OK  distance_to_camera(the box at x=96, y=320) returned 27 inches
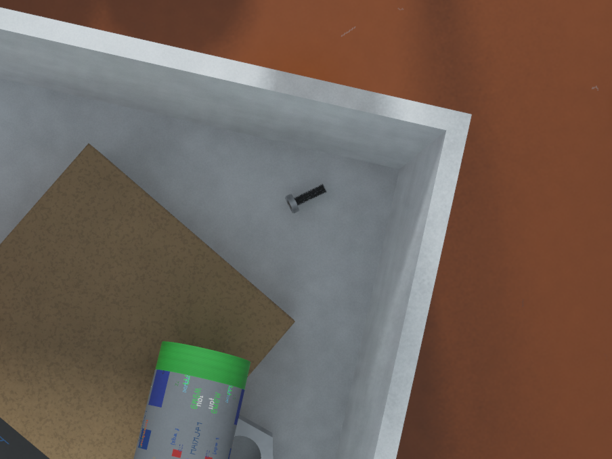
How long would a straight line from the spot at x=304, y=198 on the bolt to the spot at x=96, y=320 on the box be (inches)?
Straight line: 6.3 inches.

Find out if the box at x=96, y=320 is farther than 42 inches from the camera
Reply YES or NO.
NO

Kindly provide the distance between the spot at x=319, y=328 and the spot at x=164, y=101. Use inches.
It comes to 7.3 inches.

